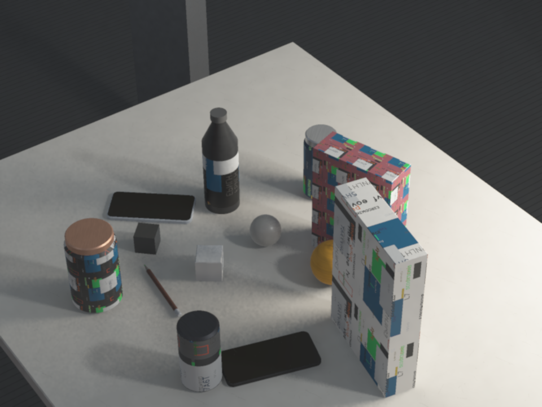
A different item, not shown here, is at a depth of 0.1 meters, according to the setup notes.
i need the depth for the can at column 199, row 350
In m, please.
~1.9 meters
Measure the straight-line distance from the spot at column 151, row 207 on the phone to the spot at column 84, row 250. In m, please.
~0.3 meters
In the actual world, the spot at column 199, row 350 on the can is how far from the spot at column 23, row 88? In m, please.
~2.4 meters
